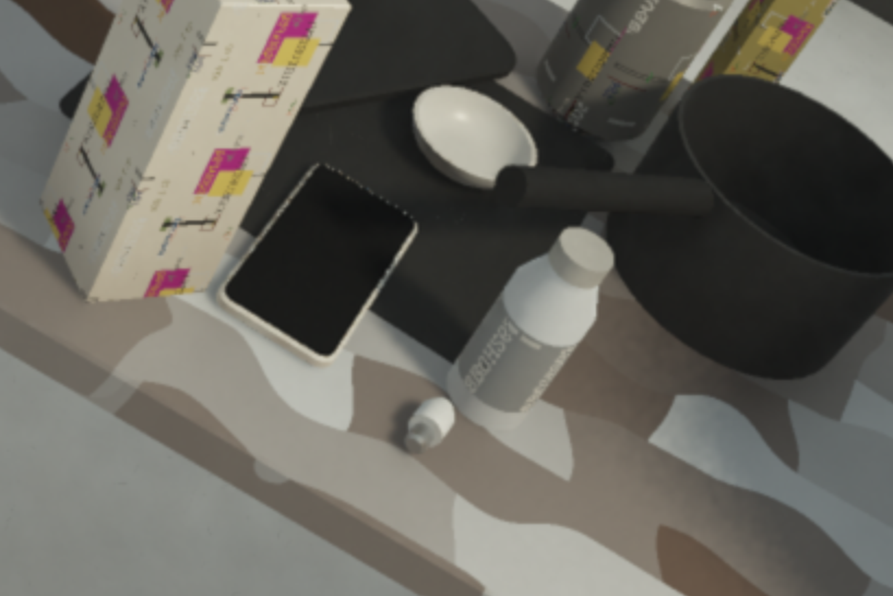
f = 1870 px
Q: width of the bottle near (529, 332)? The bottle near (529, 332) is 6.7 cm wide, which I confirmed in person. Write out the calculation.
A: Physical size ≈ 6.7 cm (given)
Answer: 6.7 cm
